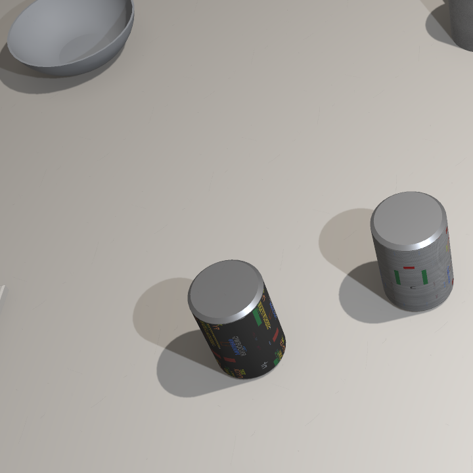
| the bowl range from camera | 134 cm |
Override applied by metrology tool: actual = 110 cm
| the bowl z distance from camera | 110 cm |
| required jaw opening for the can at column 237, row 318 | 6 cm |
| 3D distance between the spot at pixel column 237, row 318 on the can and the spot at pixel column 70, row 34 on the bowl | 56 cm |
